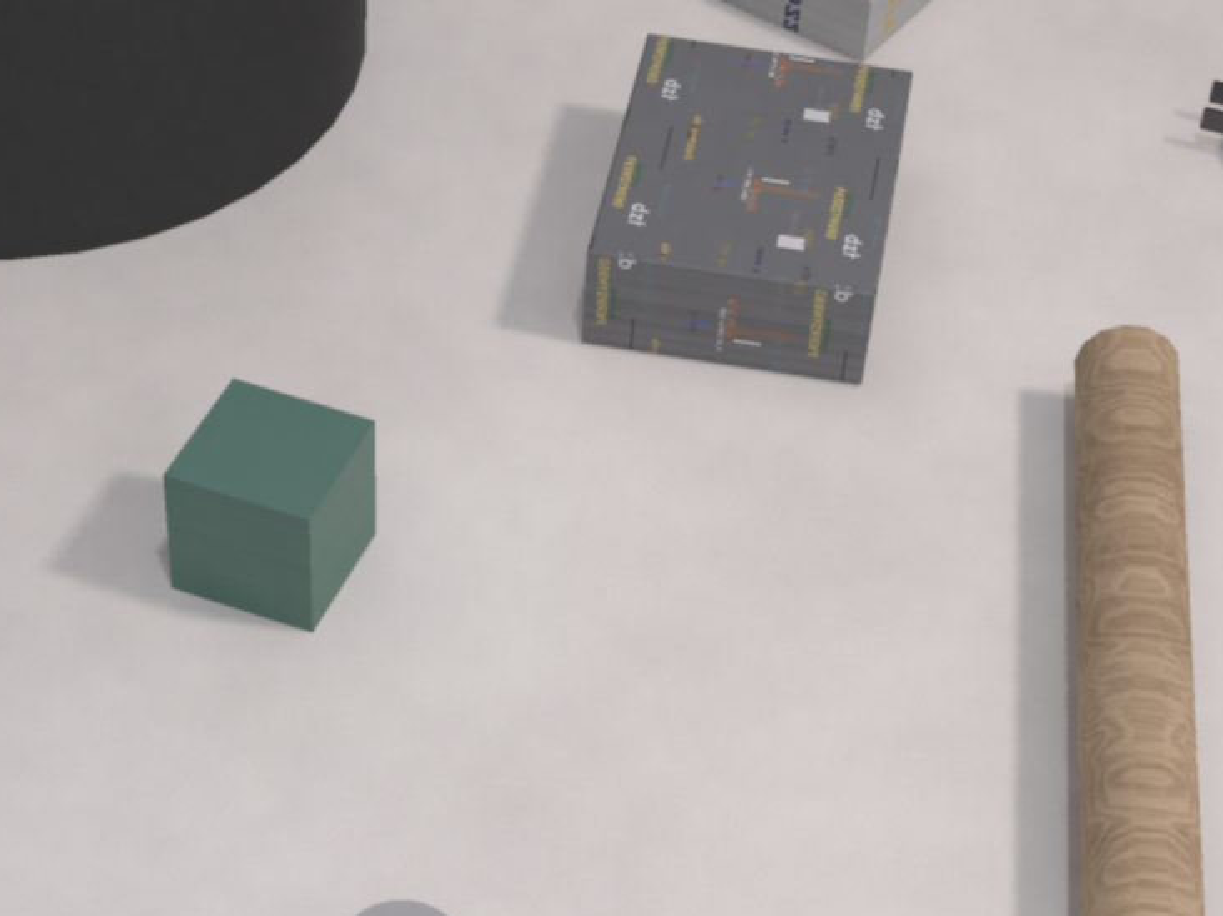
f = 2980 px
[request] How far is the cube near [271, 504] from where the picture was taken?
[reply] 62.9cm.
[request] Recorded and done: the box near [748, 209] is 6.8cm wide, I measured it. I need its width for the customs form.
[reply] 6.8cm.
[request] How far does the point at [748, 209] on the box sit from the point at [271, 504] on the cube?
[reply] 15.6cm.
